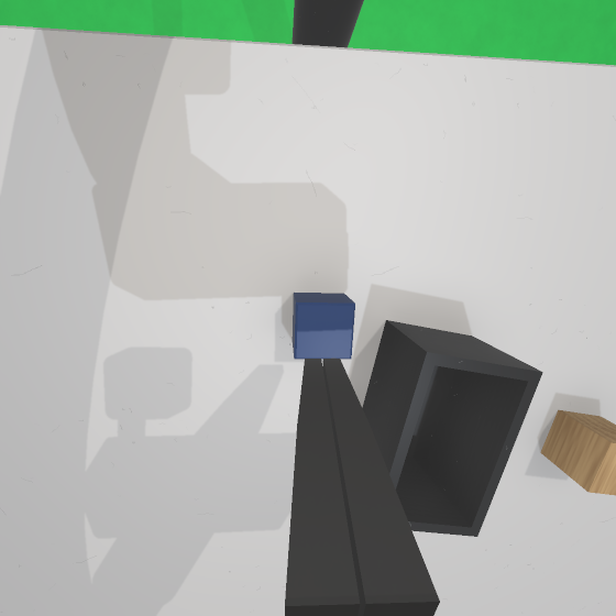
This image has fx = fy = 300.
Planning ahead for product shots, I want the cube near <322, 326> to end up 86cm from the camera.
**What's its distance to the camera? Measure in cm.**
Roughly 15.8cm.

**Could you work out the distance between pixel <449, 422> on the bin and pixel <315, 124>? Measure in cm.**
Roughly 20.2cm.

